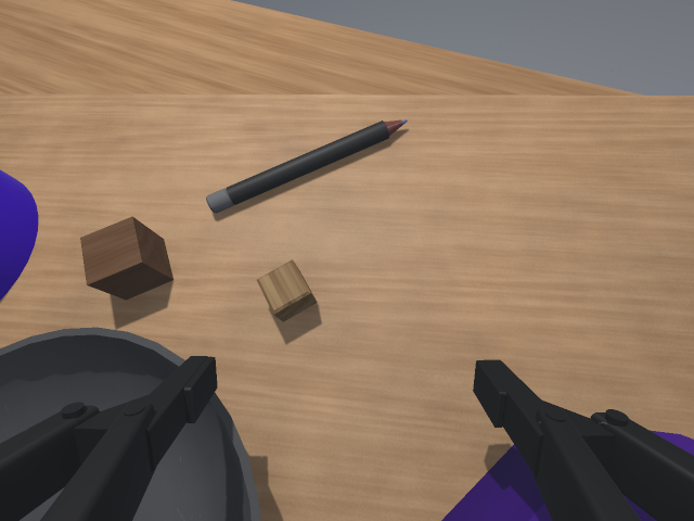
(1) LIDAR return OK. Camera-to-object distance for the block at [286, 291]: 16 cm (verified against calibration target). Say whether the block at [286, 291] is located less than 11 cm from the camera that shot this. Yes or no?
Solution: No
